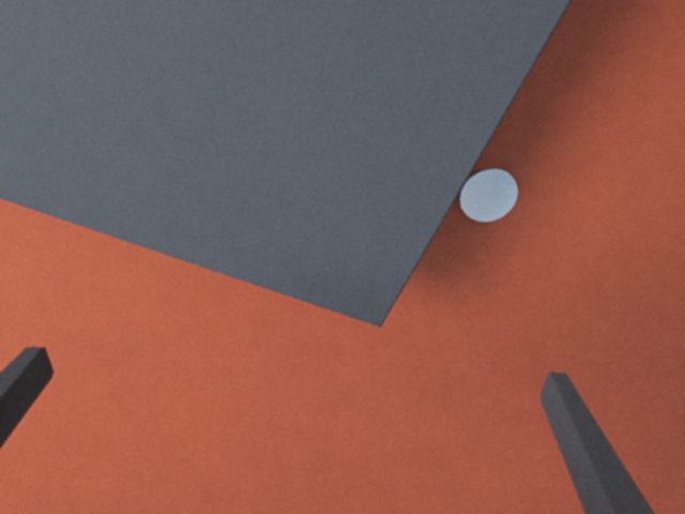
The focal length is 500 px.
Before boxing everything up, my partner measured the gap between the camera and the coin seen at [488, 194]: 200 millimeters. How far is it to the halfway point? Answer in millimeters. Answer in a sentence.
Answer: It works out to 100 millimeters.
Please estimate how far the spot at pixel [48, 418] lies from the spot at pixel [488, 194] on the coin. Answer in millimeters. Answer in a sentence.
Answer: Measured in 3D, the distance from the spot at pixel [488, 194] on the coin to the spot at pixel [48, 418] is 257 millimeters.
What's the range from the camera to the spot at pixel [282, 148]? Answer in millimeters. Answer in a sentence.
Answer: The spot at pixel [282, 148] is at a depth of 143 millimeters.
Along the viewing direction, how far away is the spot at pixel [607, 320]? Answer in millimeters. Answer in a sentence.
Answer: The depth of the spot at pixel [607, 320] is 235 millimeters.
